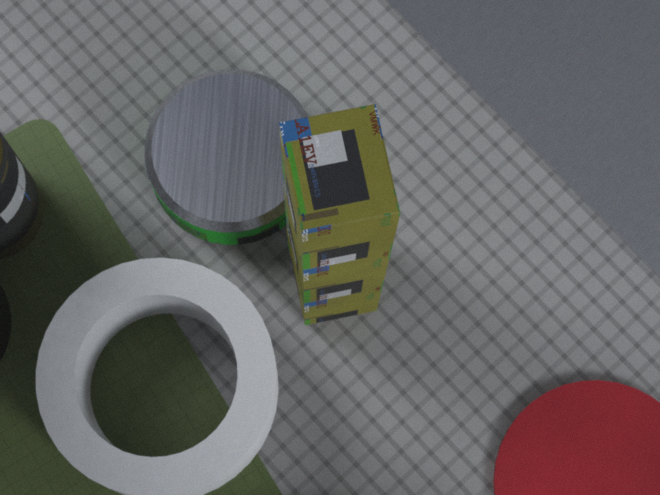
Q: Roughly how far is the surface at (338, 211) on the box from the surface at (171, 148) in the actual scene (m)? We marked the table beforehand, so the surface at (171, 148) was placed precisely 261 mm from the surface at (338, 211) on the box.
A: That's given as 0.261 m.
